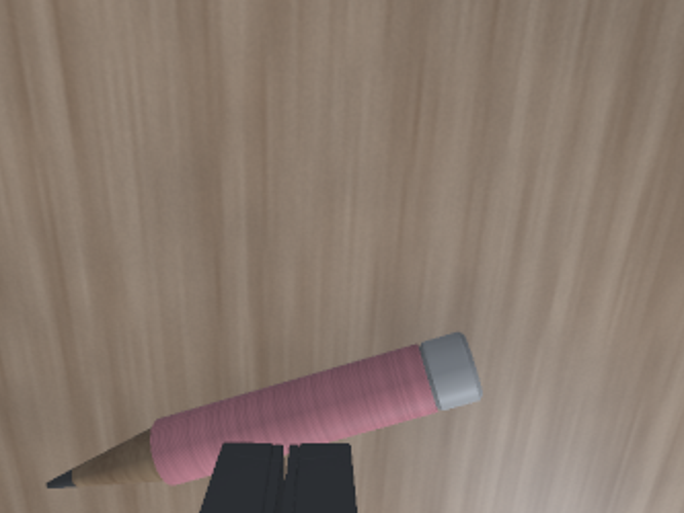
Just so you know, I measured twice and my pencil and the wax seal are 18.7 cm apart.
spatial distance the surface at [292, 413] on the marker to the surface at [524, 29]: 8.9 cm.
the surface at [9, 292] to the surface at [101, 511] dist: 6.4 cm.
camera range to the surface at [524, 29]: 11.8 cm.
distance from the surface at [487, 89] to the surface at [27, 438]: 13.2 cm.
